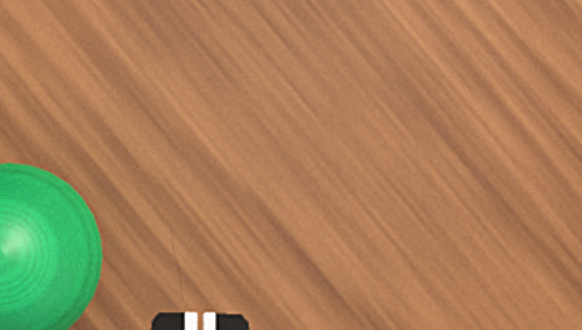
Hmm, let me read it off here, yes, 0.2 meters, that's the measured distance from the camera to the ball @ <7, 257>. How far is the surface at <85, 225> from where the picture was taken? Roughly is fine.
Approx. 0.22 meters.
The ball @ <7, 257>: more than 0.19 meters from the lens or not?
Yes.
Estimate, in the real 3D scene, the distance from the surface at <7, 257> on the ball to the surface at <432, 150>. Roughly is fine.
Approx. 0.12 meters.
